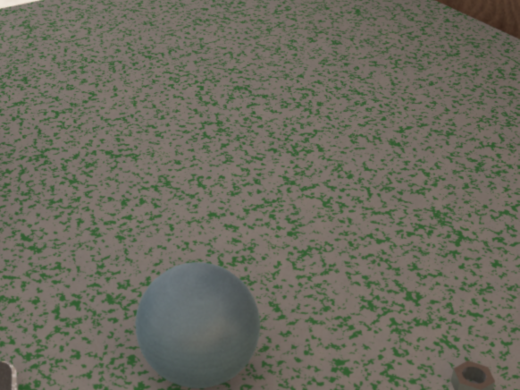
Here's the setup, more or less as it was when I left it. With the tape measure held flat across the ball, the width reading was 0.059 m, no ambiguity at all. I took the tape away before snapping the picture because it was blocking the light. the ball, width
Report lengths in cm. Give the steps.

Actual span = 5.9 cm (from the question)
No estimate is needed, so the answer is 5.9 cm.
